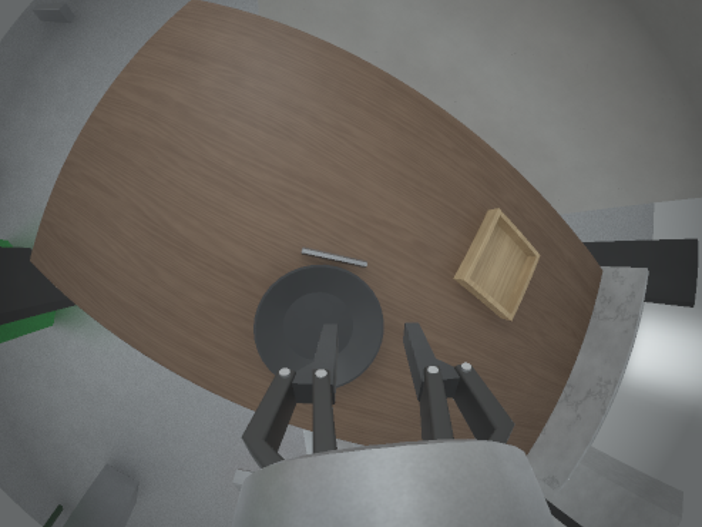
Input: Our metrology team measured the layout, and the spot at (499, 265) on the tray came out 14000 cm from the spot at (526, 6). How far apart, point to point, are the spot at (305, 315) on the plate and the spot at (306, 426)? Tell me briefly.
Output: ~16.7 cm
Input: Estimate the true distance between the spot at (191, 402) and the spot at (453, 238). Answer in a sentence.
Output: It comes to 142.9 cm.
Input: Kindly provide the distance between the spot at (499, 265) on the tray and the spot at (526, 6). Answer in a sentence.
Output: It looks closer to 46.6 cm, so I'd double-check that 14000 cm.
